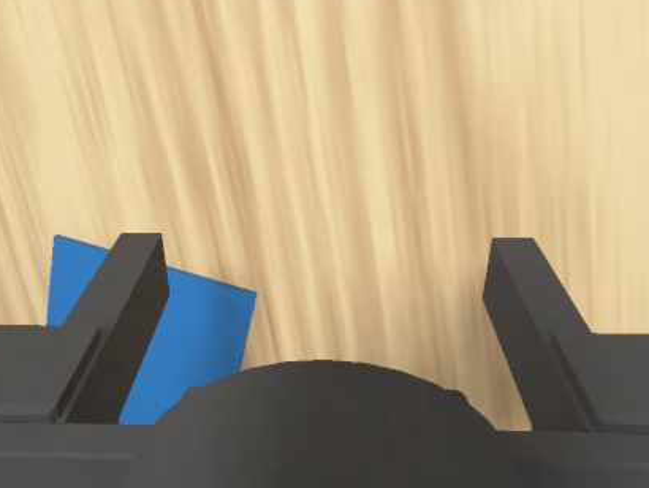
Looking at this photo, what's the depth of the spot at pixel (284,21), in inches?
7.1
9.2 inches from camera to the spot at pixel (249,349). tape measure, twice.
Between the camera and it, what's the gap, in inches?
9.2
